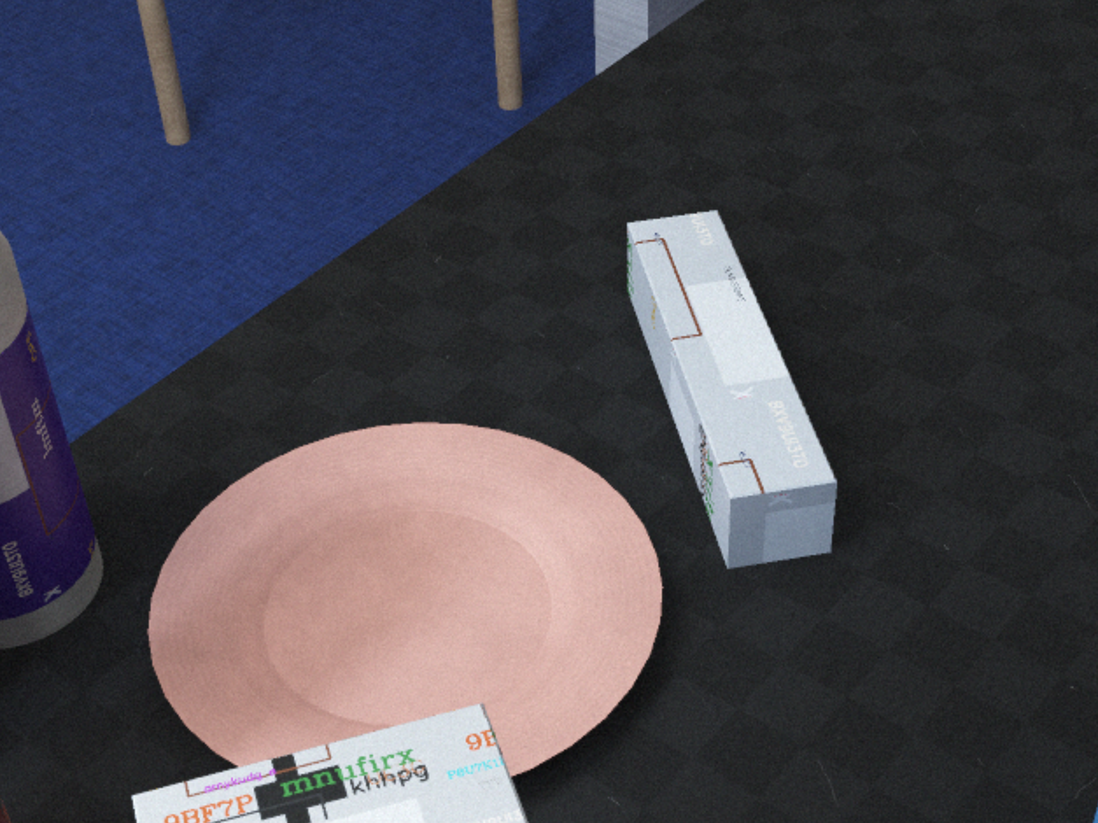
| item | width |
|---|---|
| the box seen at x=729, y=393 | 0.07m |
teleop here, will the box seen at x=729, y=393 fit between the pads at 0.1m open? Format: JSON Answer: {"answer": true}
